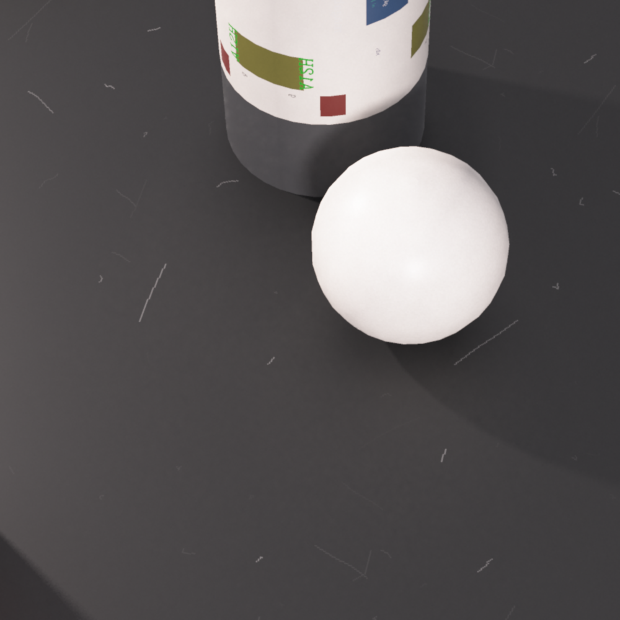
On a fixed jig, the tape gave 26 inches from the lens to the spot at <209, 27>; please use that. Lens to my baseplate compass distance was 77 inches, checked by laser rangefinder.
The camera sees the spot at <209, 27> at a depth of 26 inches.
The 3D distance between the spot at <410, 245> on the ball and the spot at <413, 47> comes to 3 inches.
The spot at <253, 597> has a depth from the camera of 21 inches.
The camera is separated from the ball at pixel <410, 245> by 21 inches.
